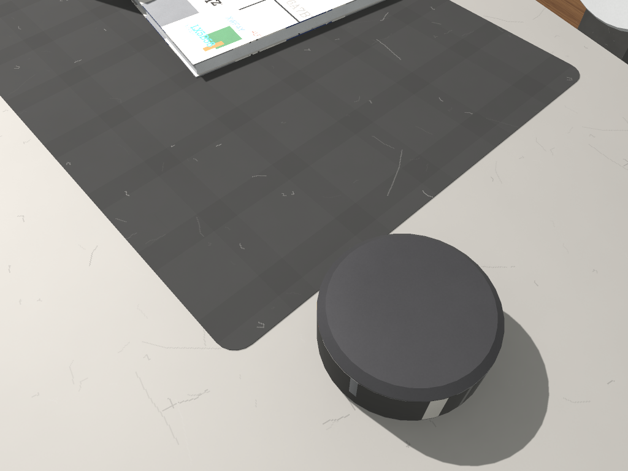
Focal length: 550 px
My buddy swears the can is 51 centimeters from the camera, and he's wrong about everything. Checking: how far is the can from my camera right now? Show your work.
Actual size: about 8.3 cm
Endpoints: (316, 327), (503, 327)
Size in the image = 503 - 316 = 187 px
Distance = focal length * actual size / size in the image = 550 * 8.3 / 187 = 24.4 cm
